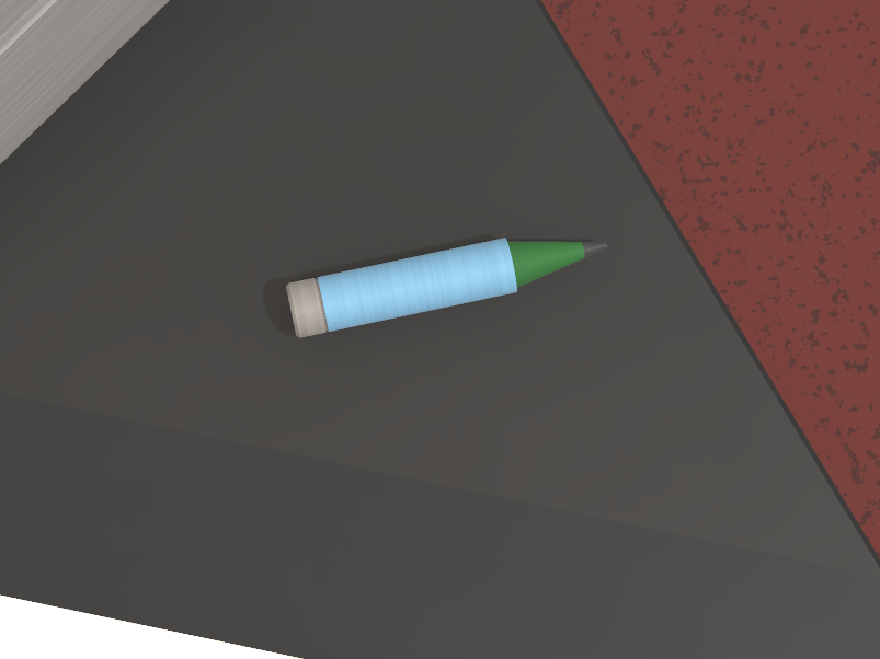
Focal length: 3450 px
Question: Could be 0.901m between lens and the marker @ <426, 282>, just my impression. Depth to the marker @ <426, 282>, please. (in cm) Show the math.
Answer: Physical span ~ 10.4 cm
Edge pixels: (292, 311), (606, 244)
Span in the image = sqrt((606 - 292)**2 + (311 - 244)**2) = 321 px
Distance = focal length * physical span / span in the image = 3450 * 10.4 / 321 = 111.8 cm
